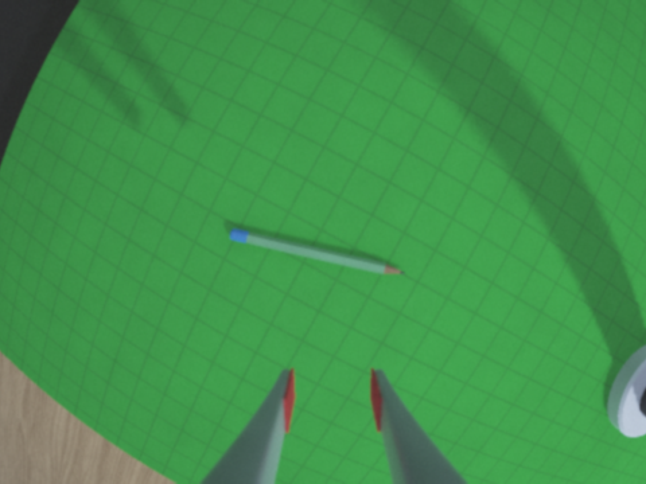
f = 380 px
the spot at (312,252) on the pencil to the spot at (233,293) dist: 6.3 cm
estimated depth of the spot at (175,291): 25.4 cm
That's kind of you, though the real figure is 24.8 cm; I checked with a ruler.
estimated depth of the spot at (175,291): 24.8 cm
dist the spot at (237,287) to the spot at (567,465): 32.3 cm
